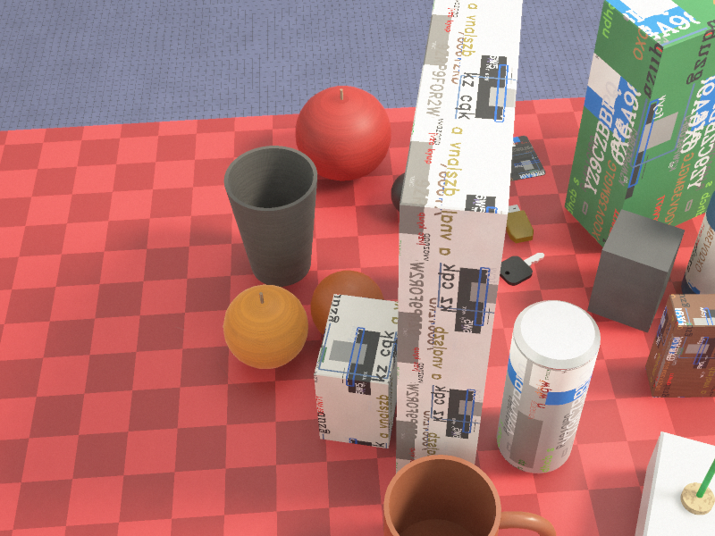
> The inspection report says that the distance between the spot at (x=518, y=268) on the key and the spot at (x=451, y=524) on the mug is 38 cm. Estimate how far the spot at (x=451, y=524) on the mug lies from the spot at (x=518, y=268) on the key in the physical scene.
38 cm
